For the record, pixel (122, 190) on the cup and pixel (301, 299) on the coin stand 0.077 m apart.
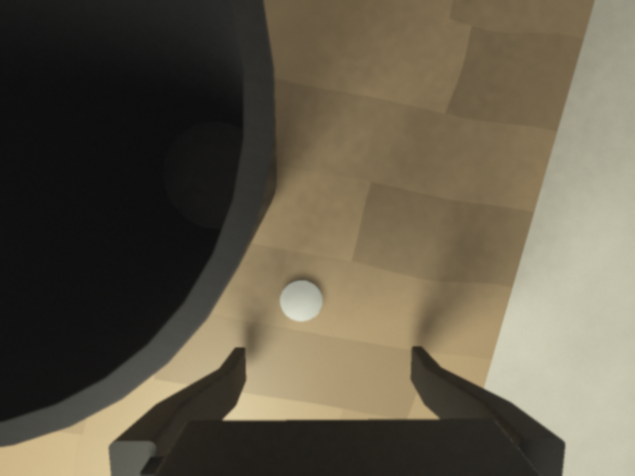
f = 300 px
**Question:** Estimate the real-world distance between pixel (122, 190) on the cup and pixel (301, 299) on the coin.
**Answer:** 0.077 m

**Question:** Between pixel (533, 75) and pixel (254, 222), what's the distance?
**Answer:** 0.148 m

